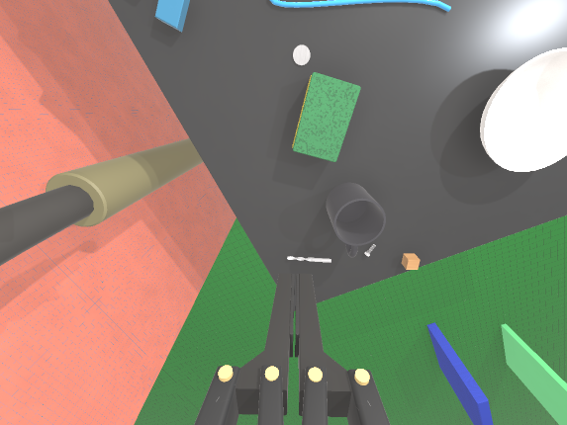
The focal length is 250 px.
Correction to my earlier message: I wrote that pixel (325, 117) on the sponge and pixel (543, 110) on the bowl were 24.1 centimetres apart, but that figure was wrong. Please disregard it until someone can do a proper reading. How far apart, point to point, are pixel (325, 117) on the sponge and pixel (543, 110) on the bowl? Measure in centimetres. 31.9 centimetres
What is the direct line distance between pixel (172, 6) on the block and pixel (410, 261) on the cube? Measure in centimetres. 49.8 centimetres
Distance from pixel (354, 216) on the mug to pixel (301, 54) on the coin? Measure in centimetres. 25 centimetres
